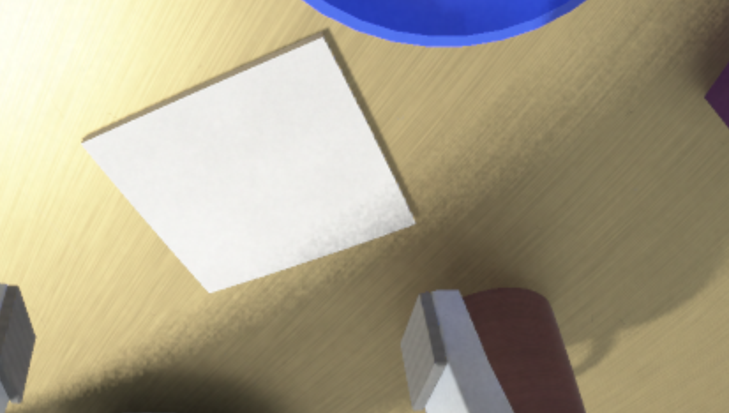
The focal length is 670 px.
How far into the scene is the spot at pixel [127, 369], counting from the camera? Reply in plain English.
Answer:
It's 30.1cm away.
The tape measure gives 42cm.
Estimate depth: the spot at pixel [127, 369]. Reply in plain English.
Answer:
42cm, going by the figure you gave.
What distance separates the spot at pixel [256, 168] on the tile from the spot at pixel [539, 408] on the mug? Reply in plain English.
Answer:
19.5cm
